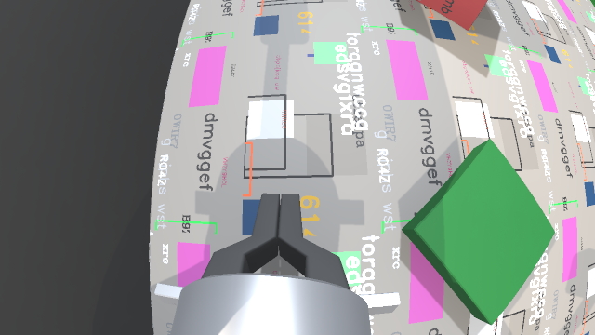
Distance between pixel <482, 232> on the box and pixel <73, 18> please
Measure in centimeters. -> 59.8 centimetres
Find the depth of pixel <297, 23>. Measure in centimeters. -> 20 centimetres
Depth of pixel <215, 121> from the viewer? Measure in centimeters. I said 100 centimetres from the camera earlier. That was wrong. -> 18.4 centimetres
